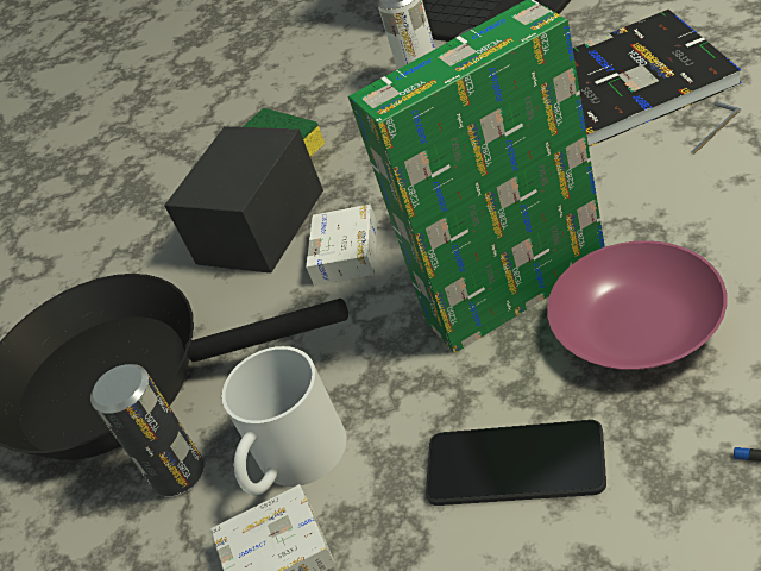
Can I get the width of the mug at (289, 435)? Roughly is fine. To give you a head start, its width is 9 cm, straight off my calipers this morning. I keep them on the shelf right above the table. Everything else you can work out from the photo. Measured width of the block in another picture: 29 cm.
9 cm

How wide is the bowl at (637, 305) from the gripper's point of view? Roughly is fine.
16 cm

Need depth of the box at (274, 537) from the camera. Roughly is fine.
88 cm

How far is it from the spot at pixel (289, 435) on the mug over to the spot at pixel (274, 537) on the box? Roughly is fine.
9 cm

